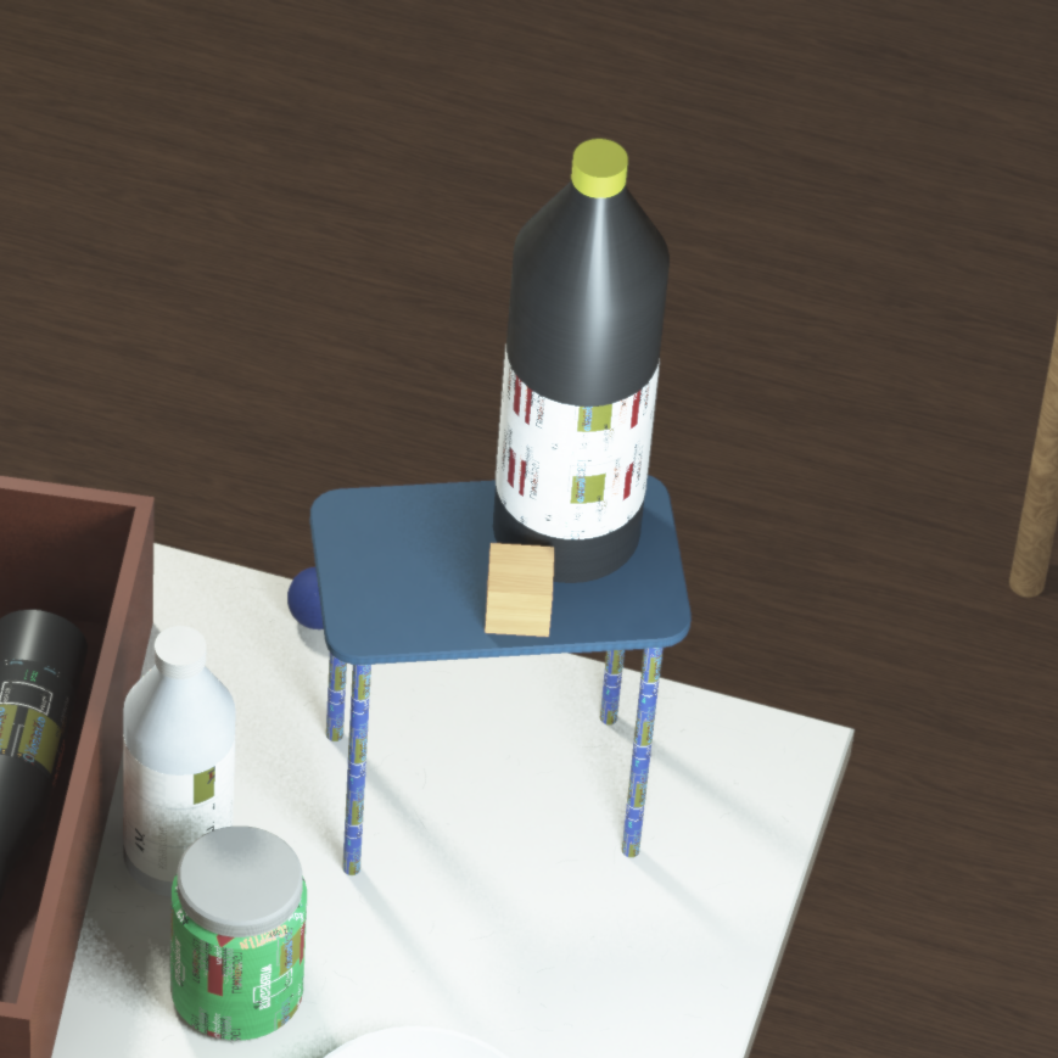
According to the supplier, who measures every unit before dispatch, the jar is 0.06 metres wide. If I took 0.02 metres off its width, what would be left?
0.04 metres
